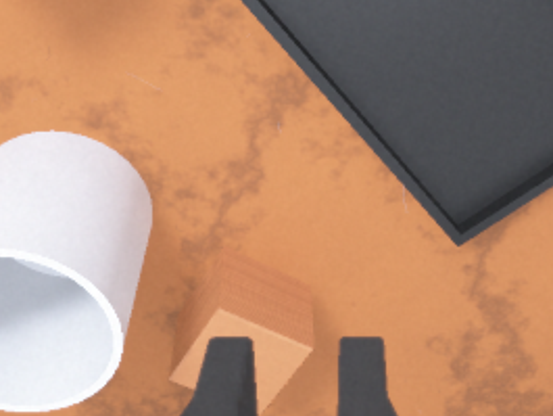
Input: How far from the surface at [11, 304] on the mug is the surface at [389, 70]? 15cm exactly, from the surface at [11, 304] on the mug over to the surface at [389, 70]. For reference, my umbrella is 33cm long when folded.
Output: It's 15cm, as stated.
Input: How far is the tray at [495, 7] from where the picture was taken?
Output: Depth: 25cm.
